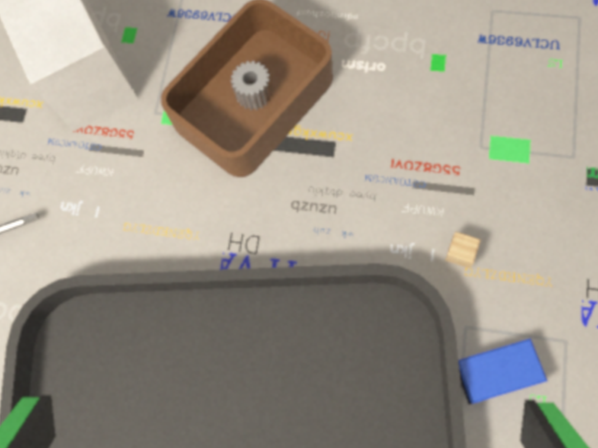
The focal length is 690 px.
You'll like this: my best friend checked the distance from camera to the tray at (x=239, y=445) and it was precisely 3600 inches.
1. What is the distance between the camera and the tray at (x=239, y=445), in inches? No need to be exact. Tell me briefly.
It looks closer to 17 inches, so I'd double-check that 3600 inches.
